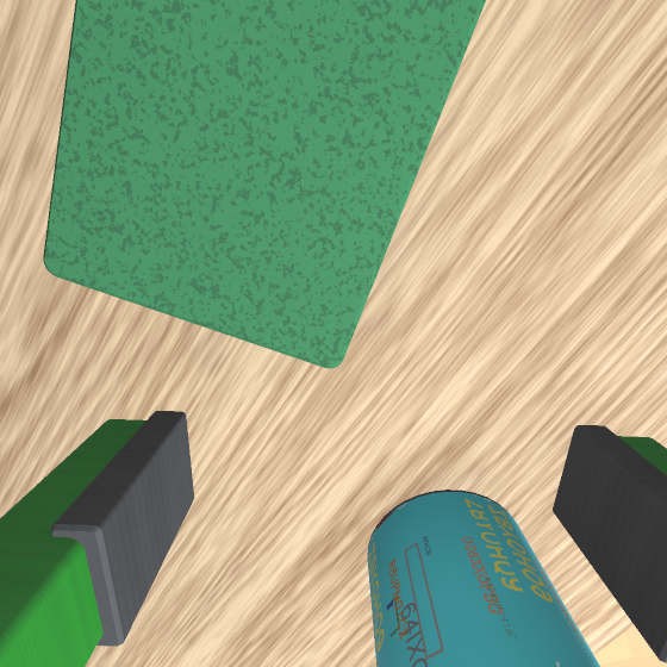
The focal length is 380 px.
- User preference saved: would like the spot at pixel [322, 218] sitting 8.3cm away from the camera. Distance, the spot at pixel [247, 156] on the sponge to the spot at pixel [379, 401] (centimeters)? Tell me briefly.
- Roughly 7.8cm.
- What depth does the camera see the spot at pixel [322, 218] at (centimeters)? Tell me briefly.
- That's 7.3cm.
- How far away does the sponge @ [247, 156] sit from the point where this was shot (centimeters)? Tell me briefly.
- It's roughly 7cm from the lens.
